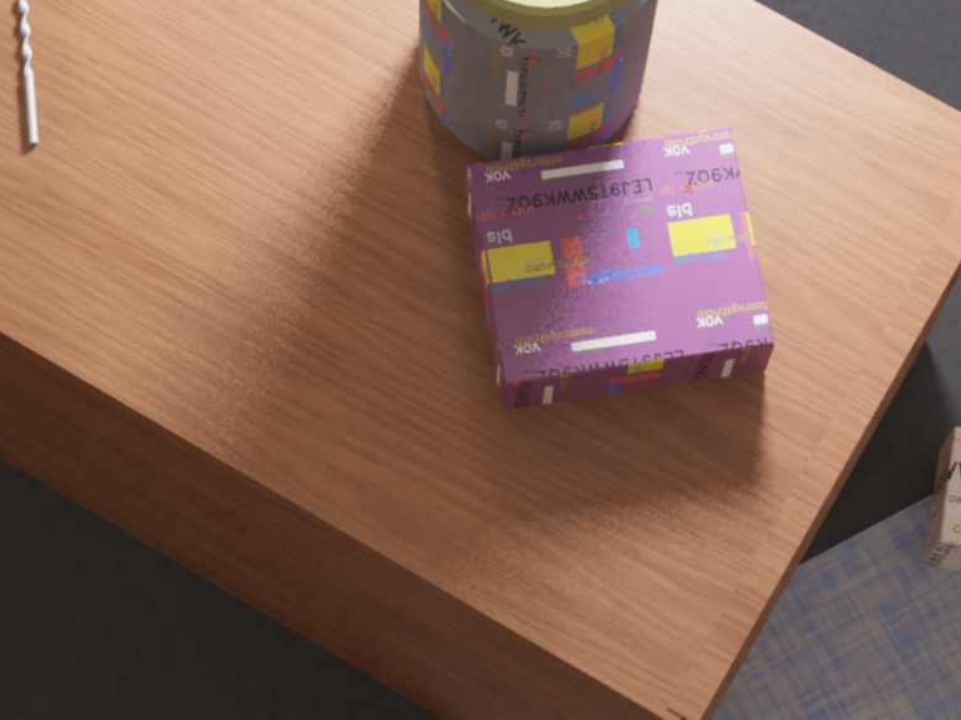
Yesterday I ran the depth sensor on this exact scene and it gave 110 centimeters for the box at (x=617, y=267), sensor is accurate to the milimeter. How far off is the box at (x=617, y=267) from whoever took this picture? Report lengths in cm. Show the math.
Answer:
Distance from the camera = 110.0 cm (from the question)
No estimate is needed, so the answer is 110.0 cm.
